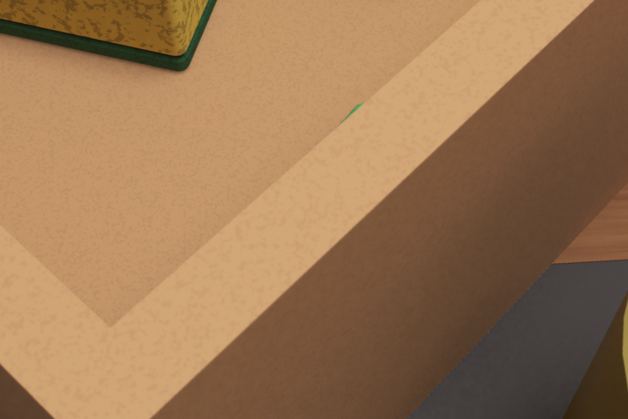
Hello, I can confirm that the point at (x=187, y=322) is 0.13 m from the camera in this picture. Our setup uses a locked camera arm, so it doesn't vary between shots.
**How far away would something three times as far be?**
0.39 m

